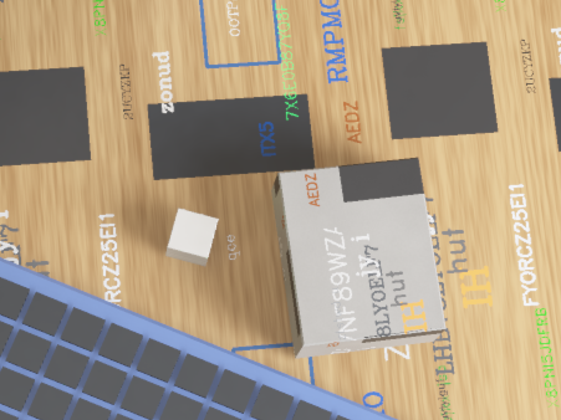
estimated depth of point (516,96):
958 millimetres
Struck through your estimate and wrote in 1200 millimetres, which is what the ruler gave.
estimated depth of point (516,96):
1200 millimetres
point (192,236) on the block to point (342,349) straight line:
112 millimetres
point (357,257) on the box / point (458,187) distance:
100 millimetres
